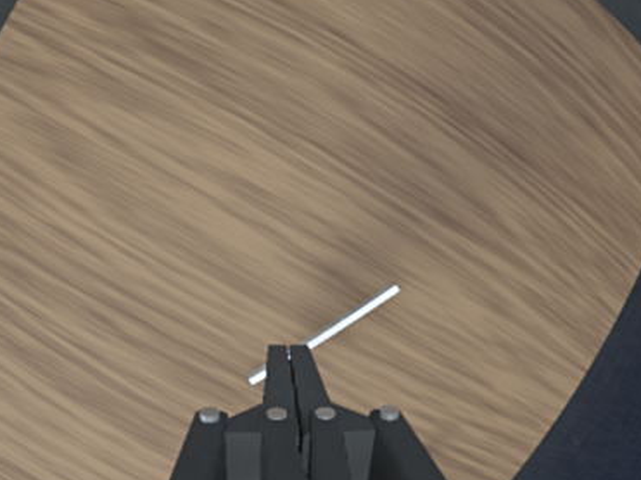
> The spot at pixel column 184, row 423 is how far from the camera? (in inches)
approximately 6.5 inches
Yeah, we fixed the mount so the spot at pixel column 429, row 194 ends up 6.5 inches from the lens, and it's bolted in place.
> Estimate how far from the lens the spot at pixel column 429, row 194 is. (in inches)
6.5 inches
